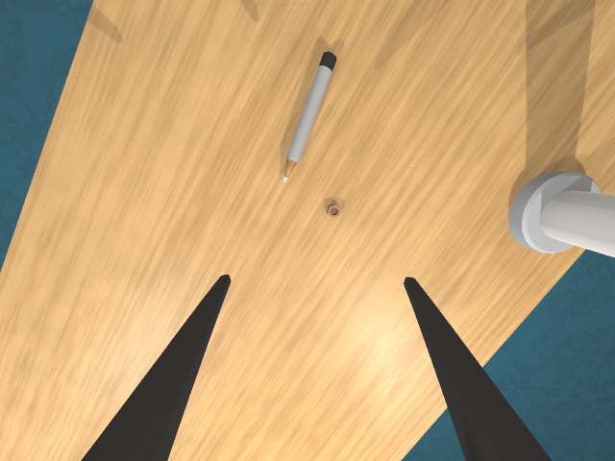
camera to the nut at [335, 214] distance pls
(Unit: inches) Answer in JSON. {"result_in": 10.5}
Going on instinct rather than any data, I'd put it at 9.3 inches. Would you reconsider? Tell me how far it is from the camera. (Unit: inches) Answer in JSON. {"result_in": 10.5}
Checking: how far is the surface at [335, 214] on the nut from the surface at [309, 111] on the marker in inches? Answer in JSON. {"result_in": 4}
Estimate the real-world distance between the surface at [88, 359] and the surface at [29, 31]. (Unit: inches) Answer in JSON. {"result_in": 43.1}
